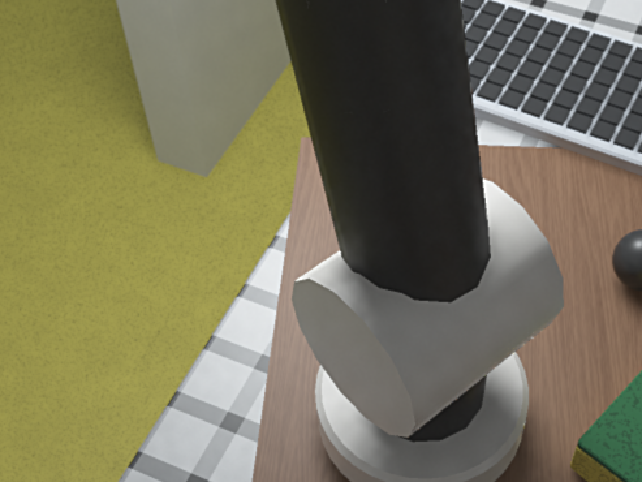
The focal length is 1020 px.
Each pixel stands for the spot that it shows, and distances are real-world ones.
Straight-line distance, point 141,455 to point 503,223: 279 millimeters.
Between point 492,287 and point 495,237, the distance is 26 millimeters.
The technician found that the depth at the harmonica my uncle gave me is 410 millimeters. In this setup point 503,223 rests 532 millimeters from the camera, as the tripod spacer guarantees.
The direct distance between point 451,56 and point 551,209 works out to 353 millimeters.
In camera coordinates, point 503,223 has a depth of 532 millimeters.
